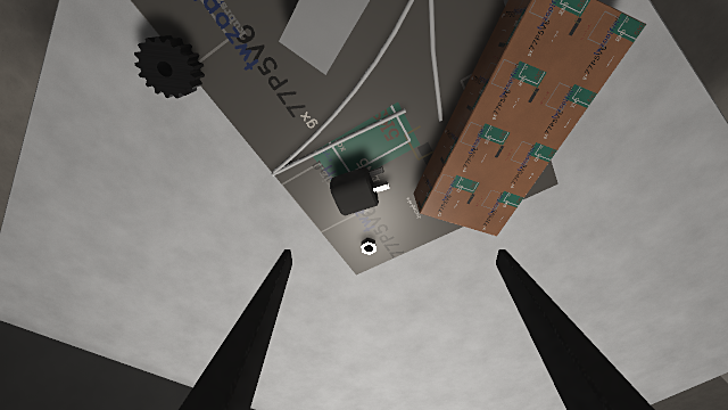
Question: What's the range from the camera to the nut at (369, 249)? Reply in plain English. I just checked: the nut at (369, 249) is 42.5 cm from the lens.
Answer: It's 42.5 cm away.

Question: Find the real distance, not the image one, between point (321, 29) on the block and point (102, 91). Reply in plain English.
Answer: 24.4 cm

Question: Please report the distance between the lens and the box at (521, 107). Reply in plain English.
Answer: Depth: 28.7 cm.

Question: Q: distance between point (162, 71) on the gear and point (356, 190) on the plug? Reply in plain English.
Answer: 21.9 cm

